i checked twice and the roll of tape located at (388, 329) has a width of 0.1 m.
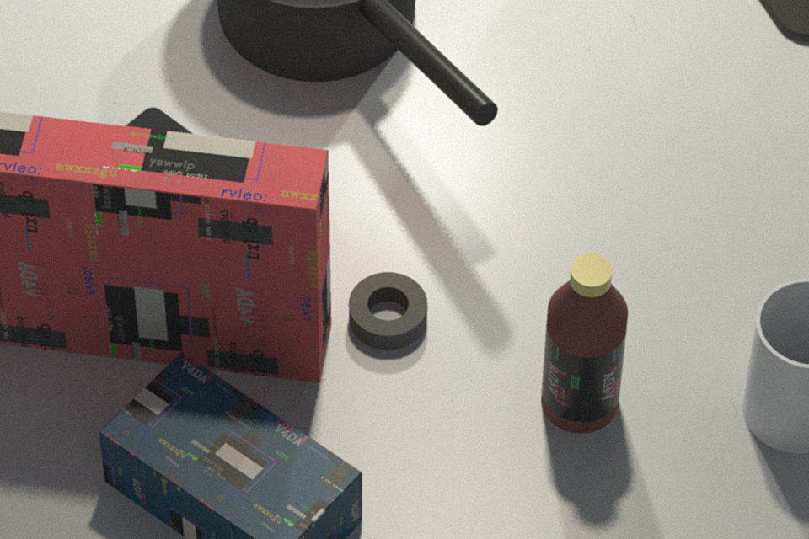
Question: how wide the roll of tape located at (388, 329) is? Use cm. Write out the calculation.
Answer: Actual size ≈ 10.0 cm (from the question)
No estimate is needed, so the answer is 10.0 cm.
